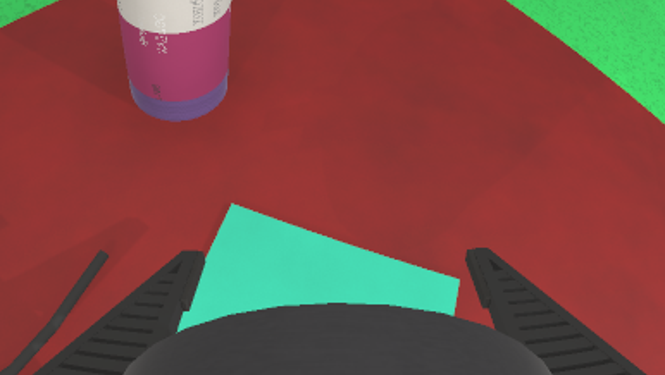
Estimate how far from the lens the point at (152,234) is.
211mm
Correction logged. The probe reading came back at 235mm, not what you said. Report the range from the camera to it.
235mm
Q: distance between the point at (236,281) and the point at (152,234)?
48mm
